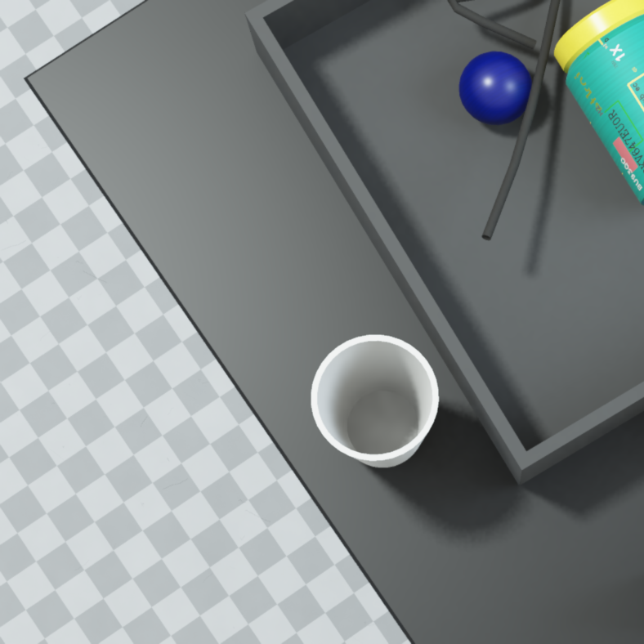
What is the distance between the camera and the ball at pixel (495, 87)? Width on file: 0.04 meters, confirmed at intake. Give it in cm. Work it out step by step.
Physical size = 4.0 cm (your figure)
Opposite edges: (460, 79), (528, 96)
Size in the image = sqrt((528 - 460)**2 + (96 - 79)**2) = 70 px
Focal length ~ 2360 px
Distance from the camera = focal length * physical size / size in the image = 2360 * 4.0 / 70 = 134.9 cm
